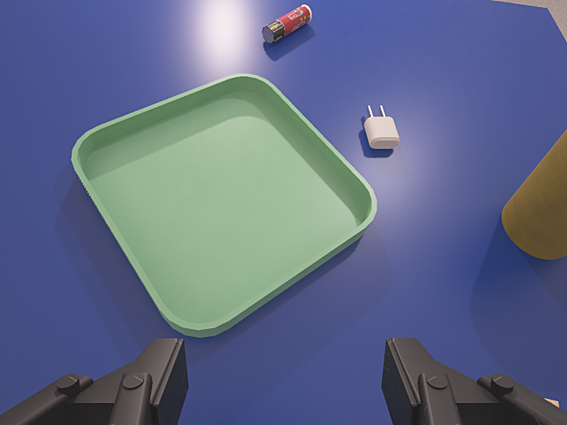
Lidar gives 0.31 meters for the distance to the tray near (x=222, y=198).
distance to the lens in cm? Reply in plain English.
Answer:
Depth: 31 cm.
